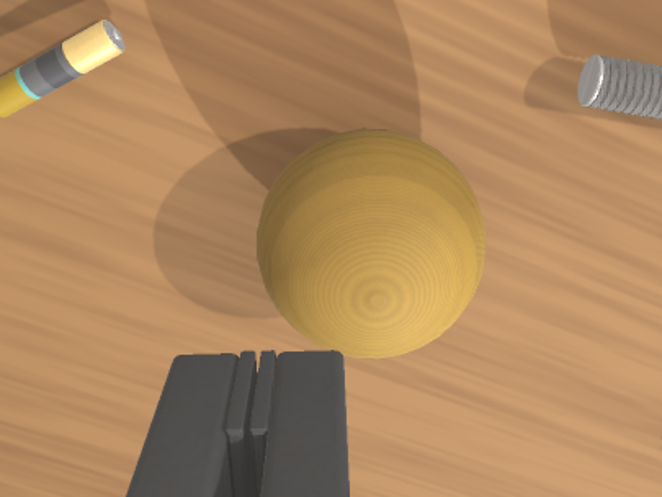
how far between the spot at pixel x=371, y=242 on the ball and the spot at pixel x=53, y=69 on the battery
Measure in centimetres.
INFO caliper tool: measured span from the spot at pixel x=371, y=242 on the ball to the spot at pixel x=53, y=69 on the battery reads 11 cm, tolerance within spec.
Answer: From what you told me, 11 cm.
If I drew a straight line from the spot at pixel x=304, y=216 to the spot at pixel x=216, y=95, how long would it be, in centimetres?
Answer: Straight line: 6.4 cm.
